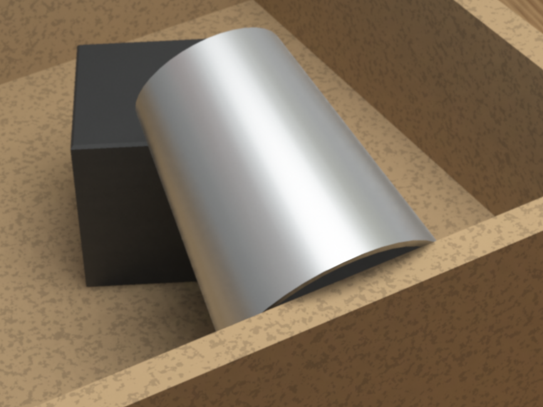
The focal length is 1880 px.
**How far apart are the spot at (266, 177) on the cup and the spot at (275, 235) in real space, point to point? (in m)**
0.018 m

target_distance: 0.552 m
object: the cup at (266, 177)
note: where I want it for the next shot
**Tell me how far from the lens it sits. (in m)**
0.513 m

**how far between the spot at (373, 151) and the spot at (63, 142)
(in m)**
0.113 m

